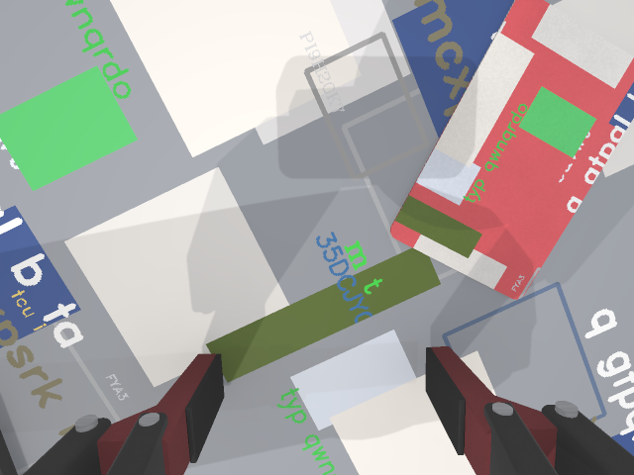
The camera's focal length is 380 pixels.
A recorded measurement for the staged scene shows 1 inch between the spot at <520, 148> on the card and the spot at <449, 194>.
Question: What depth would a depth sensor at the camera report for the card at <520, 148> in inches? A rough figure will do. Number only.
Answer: 5

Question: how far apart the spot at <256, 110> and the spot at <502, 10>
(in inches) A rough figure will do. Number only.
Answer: 3

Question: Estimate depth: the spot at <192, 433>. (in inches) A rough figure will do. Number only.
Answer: 4

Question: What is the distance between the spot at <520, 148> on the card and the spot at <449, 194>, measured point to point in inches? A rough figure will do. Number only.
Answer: 1

